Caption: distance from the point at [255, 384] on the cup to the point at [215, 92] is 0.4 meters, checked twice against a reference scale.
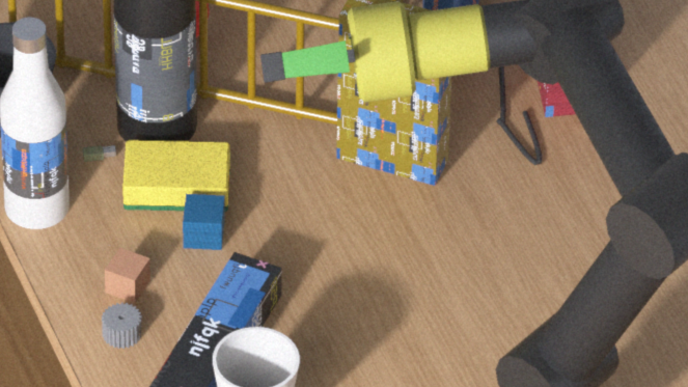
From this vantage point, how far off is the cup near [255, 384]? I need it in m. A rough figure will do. 4.8 meters.
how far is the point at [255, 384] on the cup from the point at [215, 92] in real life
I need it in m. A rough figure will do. 0.4 meters.
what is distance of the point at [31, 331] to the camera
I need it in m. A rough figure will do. 6 meters.
